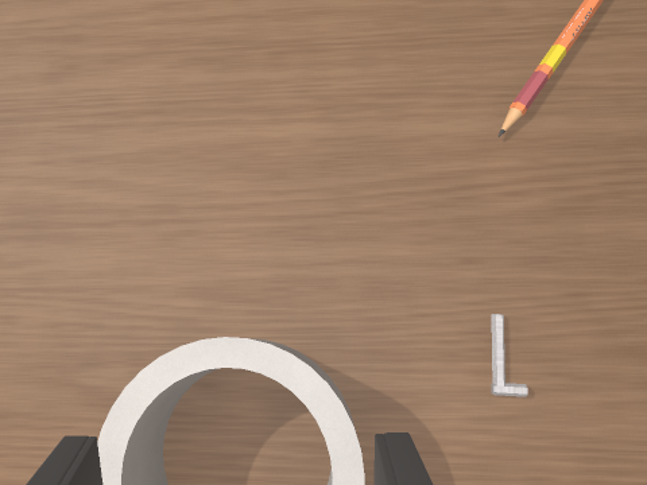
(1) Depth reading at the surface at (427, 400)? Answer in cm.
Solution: 23.4 centimeters.
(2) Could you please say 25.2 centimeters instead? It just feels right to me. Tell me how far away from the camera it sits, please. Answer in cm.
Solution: 23.4 centimeters.
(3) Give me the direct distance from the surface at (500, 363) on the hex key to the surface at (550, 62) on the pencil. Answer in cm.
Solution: 14.2 centimeters.
